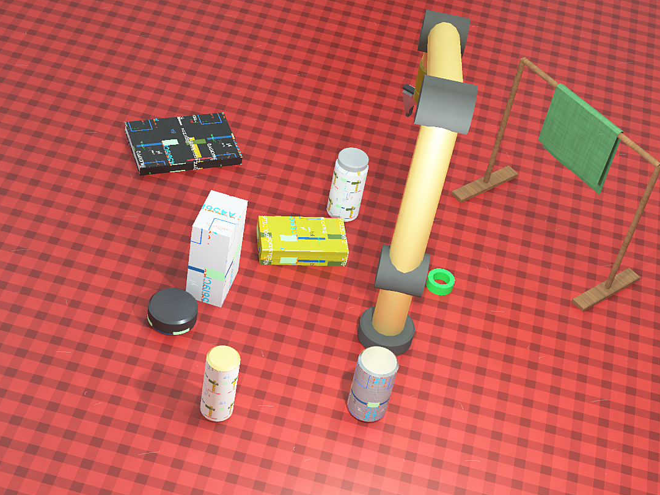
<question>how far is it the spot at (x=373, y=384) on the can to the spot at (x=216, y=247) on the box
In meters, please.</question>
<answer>I'd say 0.36 meters.</answer>
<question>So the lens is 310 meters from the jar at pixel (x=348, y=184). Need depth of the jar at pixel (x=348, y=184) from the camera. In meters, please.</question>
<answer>About 2.4 meters, going by the photo. Is 310 meters a typo?</answer>
